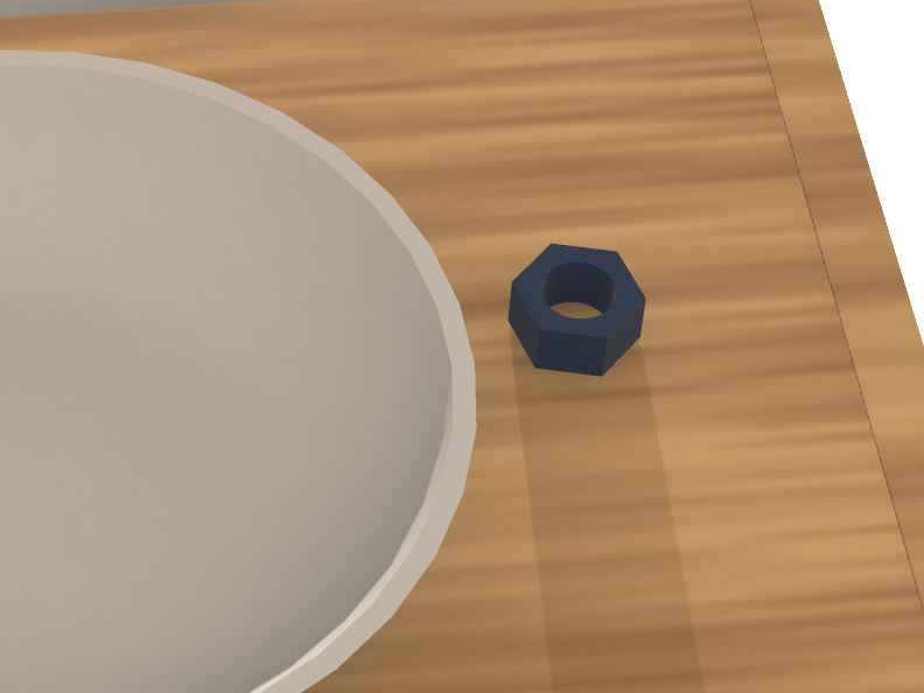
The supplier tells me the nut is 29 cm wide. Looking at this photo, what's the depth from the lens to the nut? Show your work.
29 cm can't be right, so I'll go by the picture.
Real size: about 1.8 cm
Edge pixels: (510, 301), (642, 318)
Size in pixels = sqrt((642 - 510)^2 + (318 - 301)^2) = 133 px
Focal length: about 3520 px
Depth = focal length * real size / size in pixels = 3520 * 1.8 / 133 = 47.6 cm
